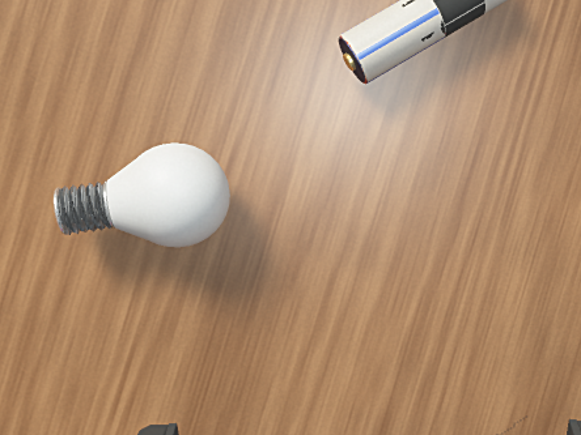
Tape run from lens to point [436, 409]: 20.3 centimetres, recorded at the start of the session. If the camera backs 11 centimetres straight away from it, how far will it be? 31.3 centimetres
